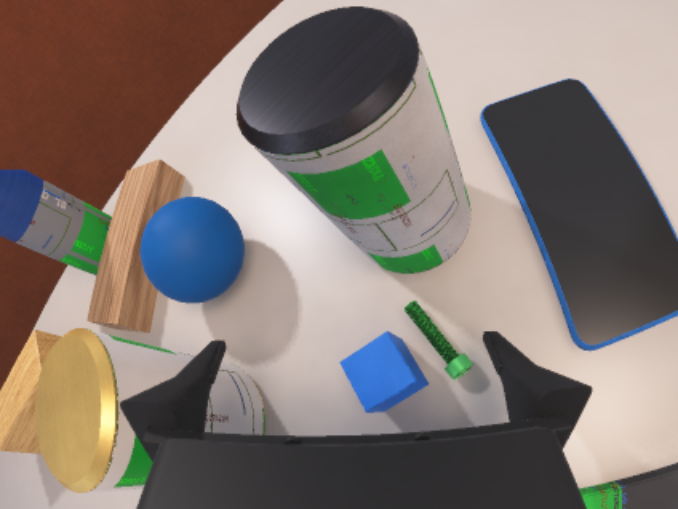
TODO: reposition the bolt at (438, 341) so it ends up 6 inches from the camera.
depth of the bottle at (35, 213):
9 inches
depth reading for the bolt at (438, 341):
7 inches
